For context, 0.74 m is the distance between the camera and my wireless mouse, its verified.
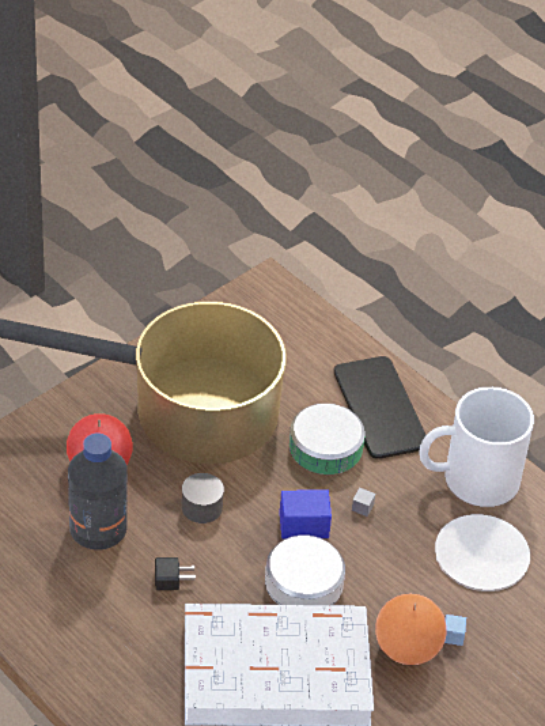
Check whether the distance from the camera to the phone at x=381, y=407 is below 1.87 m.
no
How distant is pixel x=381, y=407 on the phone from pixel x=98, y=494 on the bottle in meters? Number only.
0.4
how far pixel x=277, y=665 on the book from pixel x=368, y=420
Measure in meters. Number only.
0.38
